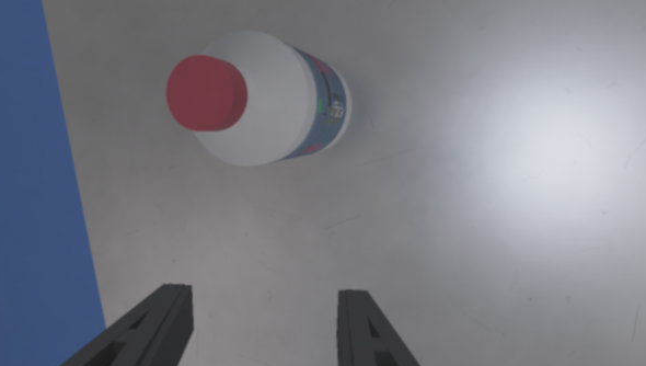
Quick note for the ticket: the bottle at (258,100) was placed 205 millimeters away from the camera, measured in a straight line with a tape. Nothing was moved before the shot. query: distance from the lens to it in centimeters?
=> The stated value is 20.5 centimetres.
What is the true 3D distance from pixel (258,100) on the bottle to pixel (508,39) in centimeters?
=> I get 17.3 centimetres.
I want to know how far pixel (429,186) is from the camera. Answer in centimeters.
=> It's 31 centimetres away.
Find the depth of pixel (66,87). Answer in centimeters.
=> That's 38.1 centimetres.
